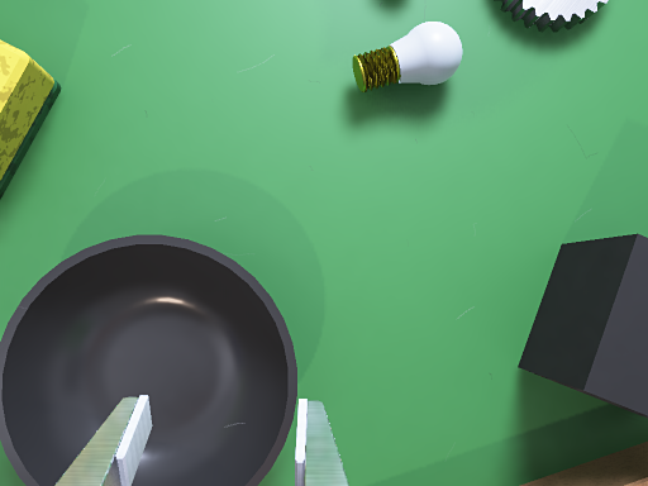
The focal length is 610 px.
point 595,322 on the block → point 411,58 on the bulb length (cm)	10.8
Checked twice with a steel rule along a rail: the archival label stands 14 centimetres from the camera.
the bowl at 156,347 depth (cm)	21.8
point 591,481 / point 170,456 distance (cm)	14.8
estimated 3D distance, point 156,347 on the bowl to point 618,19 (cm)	21.9
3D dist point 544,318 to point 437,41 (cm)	10.7
